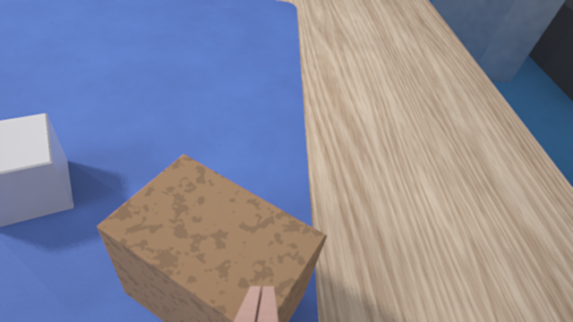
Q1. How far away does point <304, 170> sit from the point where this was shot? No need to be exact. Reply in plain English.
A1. 23 centimetres or so.

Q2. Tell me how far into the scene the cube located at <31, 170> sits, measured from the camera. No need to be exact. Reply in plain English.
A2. 17 centimetres.

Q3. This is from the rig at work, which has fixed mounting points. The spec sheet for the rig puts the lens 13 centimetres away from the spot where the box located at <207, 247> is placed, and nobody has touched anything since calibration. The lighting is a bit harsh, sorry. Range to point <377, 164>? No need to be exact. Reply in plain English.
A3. The camera is 25 centimetres from point <377, 164>.

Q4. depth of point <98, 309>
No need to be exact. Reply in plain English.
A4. It's 17 centimetres away.

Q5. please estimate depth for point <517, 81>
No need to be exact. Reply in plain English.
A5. The depth is 225 centimetres.

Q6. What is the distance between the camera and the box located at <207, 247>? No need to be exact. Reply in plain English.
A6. It's 13 centimetres, as stated.

